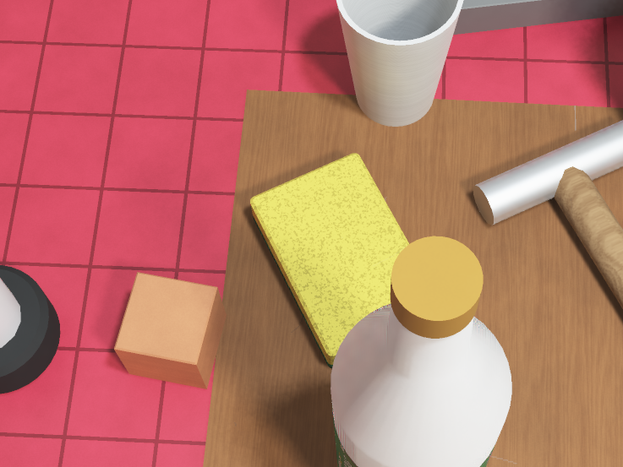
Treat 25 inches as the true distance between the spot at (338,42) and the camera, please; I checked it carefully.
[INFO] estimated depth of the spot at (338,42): 25 inches
